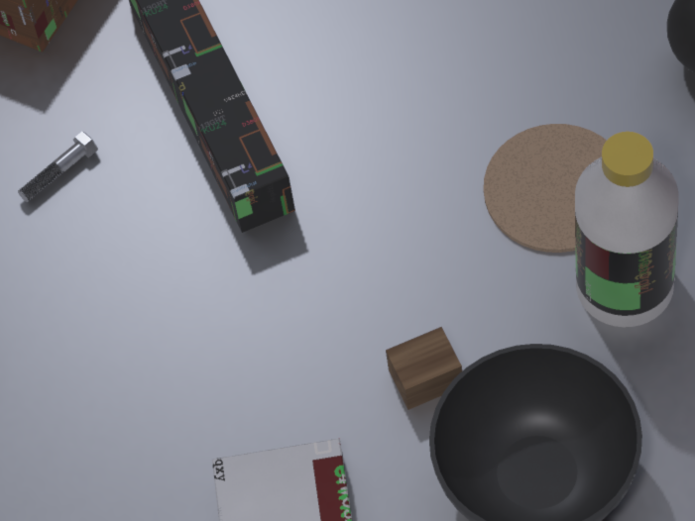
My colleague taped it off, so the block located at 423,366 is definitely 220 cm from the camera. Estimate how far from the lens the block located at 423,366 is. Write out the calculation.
Distance from the camera ≈ 220.0 cm, as given
So the depth is 220.0 cm.
